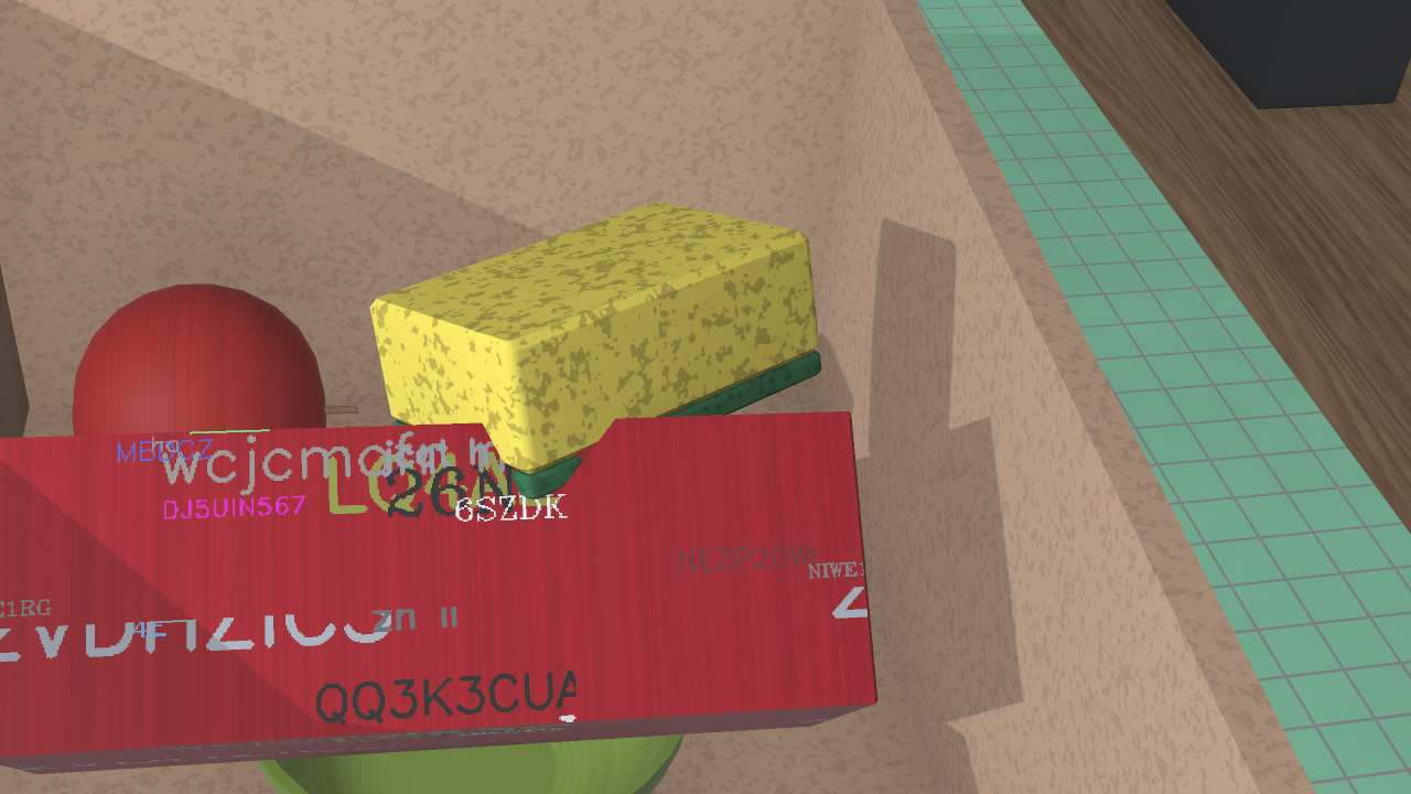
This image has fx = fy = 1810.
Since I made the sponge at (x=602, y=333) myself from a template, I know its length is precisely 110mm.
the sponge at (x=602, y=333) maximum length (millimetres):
110
